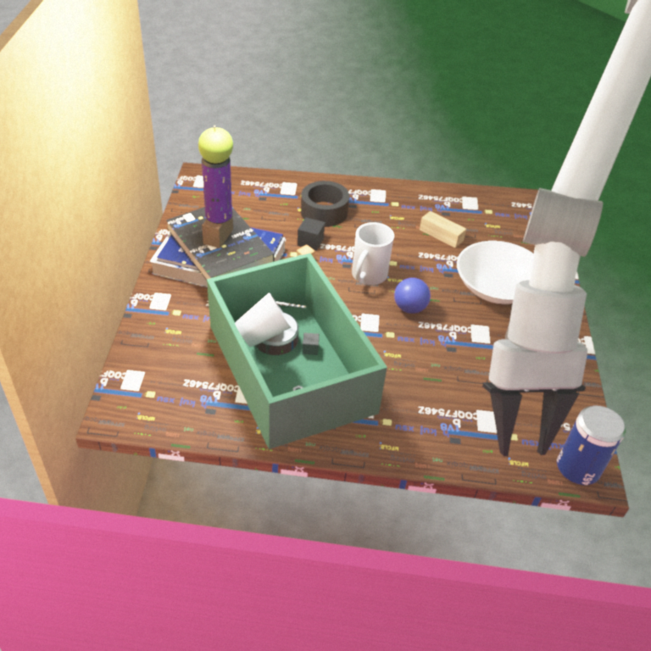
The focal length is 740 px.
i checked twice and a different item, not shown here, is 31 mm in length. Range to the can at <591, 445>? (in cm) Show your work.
Real size ~ 13.0 cm
Endpoints: (573, 482), (609, 409)
Size in pixels = sqrt((609 - 573)**2 + (482 - 409)**2) = 81 px
Distance = focal length * real size / size in pixels = 740 * 13.0 / 81 = 118.8 cm
